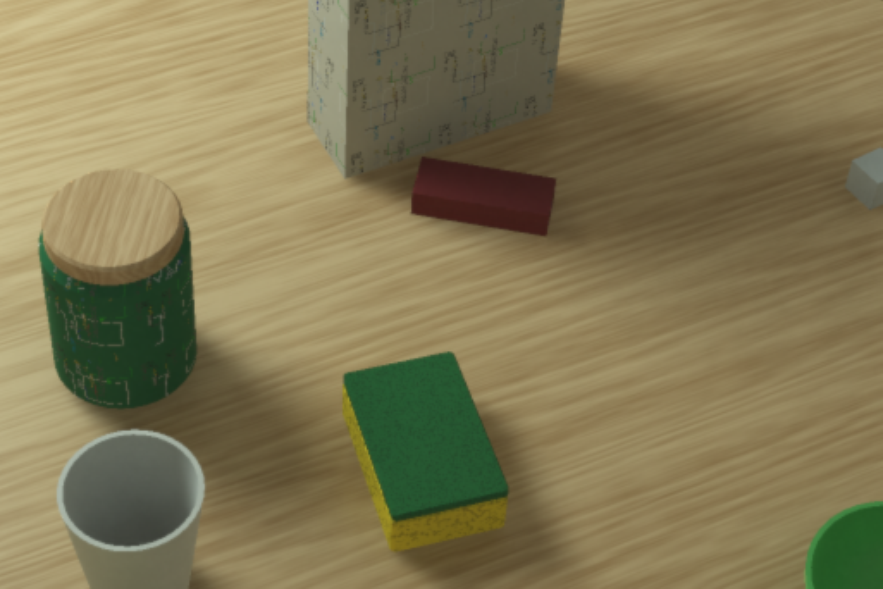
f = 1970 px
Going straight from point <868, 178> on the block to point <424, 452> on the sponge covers 38.2 cm.
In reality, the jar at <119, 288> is 8.4 cm wide.
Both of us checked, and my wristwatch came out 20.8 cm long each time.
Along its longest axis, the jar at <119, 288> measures 14.3 cm.
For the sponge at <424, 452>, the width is 7.3 cm.
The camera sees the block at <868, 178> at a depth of 129.6 cm.
